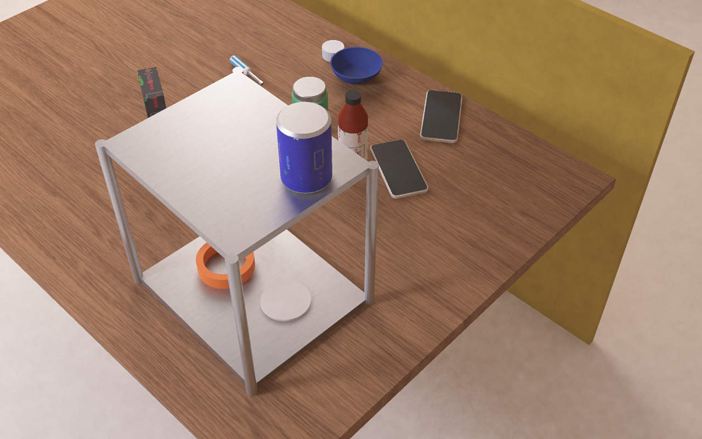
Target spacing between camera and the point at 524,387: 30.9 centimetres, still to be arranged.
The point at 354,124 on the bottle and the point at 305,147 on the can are 48.4 centimetres apart.
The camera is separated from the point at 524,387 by 217.4 centimetres.
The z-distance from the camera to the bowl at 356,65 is 192.8 centimetres.
